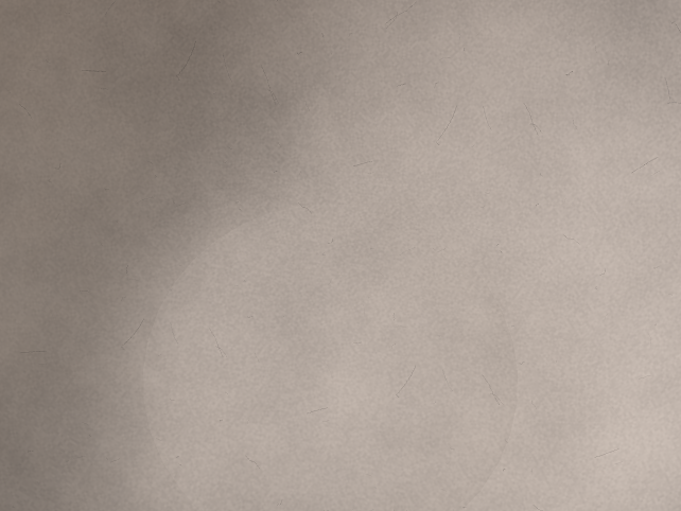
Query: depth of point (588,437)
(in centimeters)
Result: About 20.8 cm from the camera.
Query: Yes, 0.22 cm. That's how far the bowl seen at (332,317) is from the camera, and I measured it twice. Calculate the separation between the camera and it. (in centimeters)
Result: Roughly 22.1 cm. The 0.22 cm figure must have the wrong number or unit.
